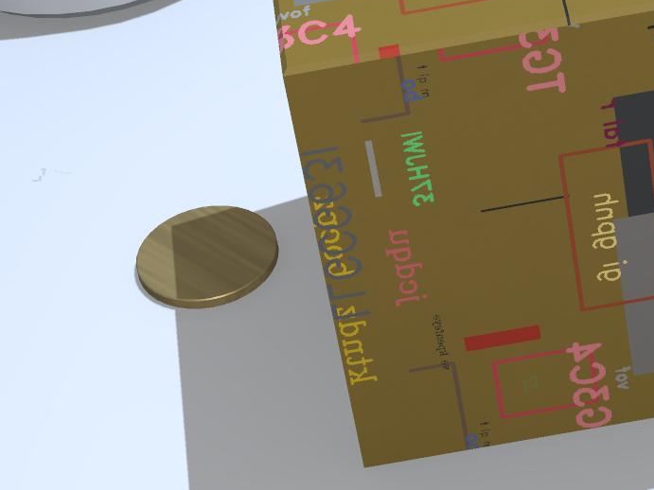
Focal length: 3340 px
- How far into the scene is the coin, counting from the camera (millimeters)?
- About 539 mm
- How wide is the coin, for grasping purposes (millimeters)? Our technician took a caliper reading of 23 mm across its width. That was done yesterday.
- 23 mm
